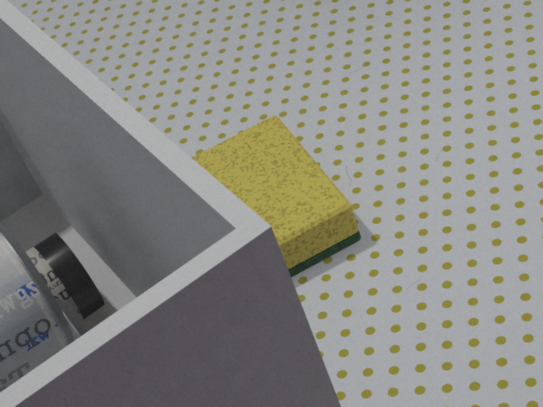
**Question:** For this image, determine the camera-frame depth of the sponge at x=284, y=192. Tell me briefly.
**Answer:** Roughly 66.1 cm.

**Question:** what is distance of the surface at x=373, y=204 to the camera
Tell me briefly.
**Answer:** About 67.8 cm from the camera.

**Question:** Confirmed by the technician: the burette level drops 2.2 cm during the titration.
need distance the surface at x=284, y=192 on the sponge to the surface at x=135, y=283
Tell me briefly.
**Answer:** Somewhere around 10.1 cm.

